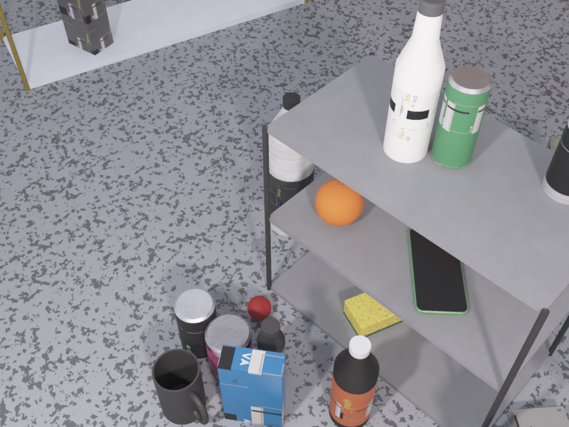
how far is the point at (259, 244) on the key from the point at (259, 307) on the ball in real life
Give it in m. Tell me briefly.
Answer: 0.173 m
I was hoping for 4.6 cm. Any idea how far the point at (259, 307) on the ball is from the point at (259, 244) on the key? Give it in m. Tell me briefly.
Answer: They're about 0.173 m apart.
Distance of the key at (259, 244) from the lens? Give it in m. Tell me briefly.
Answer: I'd estimate 1.326 m.
